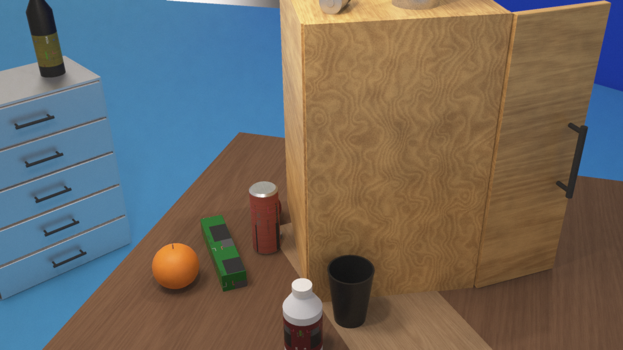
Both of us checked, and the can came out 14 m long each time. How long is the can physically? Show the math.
14 m can't be right, so I'll go by the picture.
Depth ≈ 118.9 cm
Opposite edges: (263, 181), (266, 253)
Apparent span = √((266 - 263)² + (253 - 181)²) = 72 px
Focal length ≈ 640 px
Actual span = depth × apparent span / focal length = 118.9 × 72 / 640 = 13.4 cm
